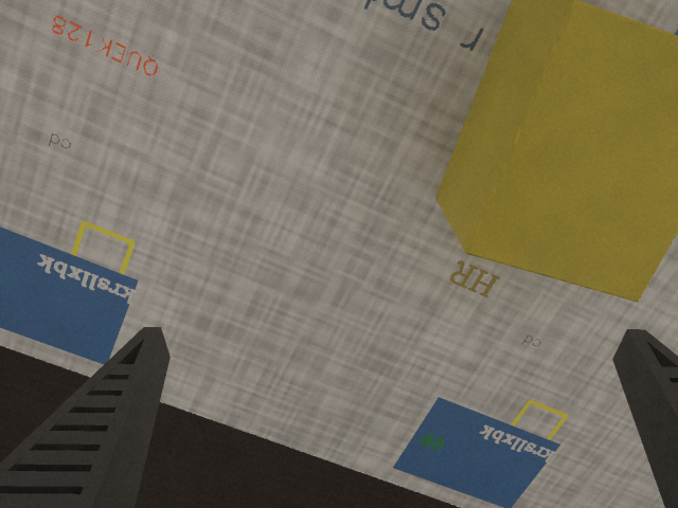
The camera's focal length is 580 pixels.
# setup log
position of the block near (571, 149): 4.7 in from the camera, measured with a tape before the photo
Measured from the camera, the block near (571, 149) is 4.7 in away.
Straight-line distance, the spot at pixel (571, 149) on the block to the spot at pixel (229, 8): 3.5 in.
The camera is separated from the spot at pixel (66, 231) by 6.6 in.
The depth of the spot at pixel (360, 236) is 6.7 in.
